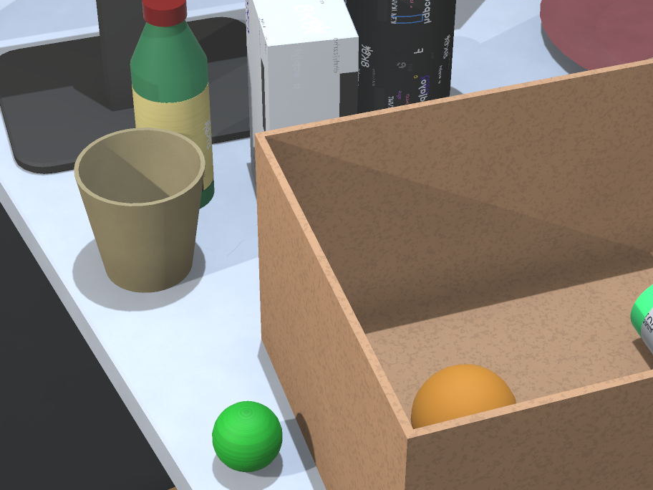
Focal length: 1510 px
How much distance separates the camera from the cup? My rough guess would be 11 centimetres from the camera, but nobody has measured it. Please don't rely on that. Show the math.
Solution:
True size ≈ 11.2 cm
Endpoints: (127, 129), (177, 283)
Apparent size = √((177 − 127)² + (283 − 129)²) = 162 px
Distance from the camera = focal length × true size ÷ apparent size = 1510 × 11.2 ÷ 162 = 104.4 cm
